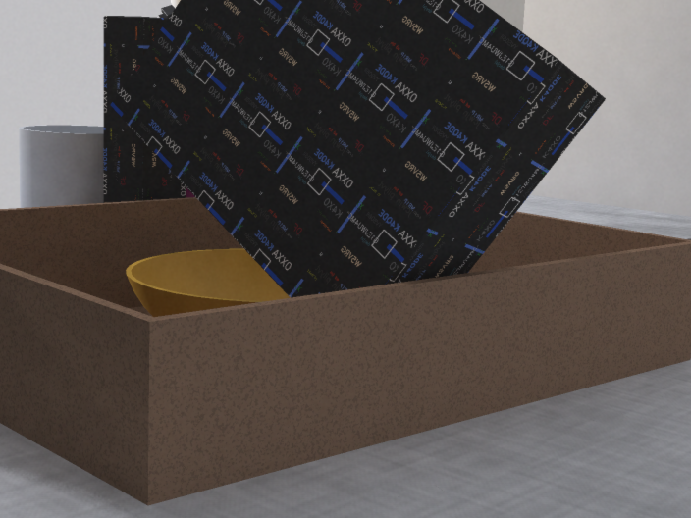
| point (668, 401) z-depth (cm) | 63.3 |
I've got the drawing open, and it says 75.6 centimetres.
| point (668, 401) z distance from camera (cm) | 75.6 |
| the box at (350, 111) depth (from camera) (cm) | 68.7 |
